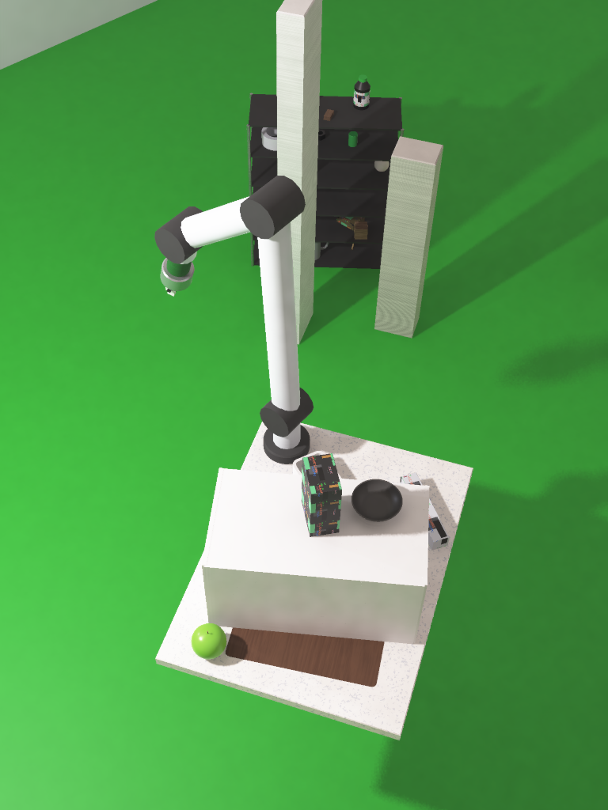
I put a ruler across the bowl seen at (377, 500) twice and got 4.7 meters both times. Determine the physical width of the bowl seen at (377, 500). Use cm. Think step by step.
4.7 meters can't be right, so I'll go by the picture.
Depth ≈ 230.4 cm
Edges: (360, 483), (393, 517)
Span in pixels = √((393 - 360)² + (517 - 483)²) = 47 px
Focal length ≈ 1030 px
Actual span = depth · span in pixels / focal length = 230.4 · 47 / 1030 = 10.5 cm
